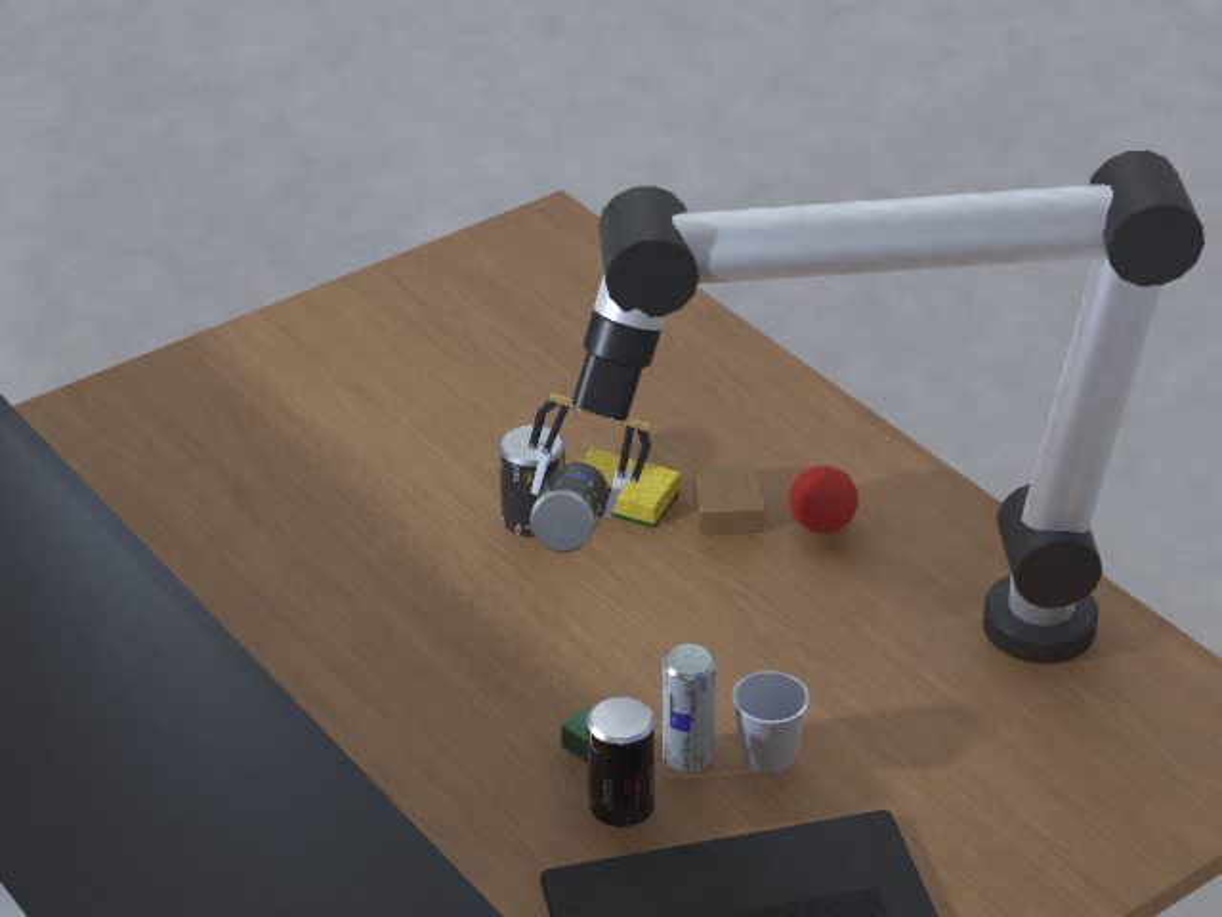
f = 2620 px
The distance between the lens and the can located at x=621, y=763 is 2.54 meters.
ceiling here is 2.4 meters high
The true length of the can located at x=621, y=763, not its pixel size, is 0.13 meters.
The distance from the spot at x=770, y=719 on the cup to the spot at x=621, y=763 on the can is 0.21 meters.
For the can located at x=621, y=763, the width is 0.06 meters.
